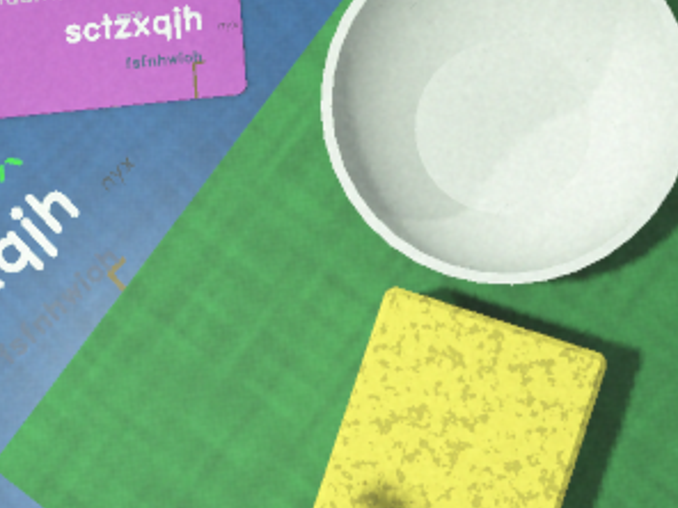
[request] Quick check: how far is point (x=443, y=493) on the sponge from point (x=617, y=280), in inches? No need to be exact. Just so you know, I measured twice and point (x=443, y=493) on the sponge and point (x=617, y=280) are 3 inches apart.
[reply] 3 inches
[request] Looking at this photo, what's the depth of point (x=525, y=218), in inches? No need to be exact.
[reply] ~10 inches
